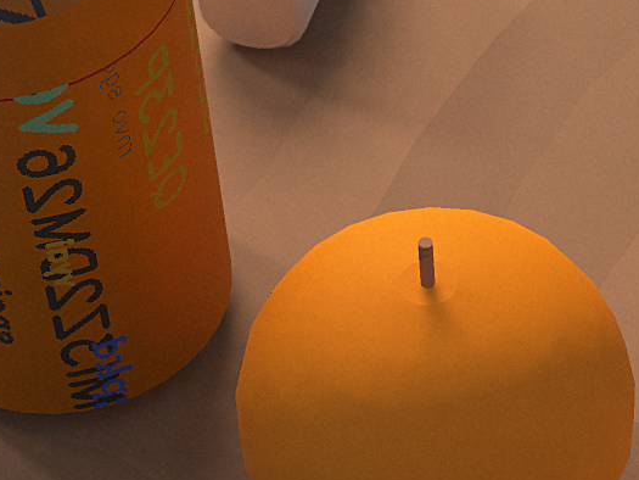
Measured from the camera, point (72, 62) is 44 centimetres away.
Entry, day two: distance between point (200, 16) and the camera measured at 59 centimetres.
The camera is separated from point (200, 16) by 59 centimetres.
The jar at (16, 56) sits 44 centimetres from the camera.
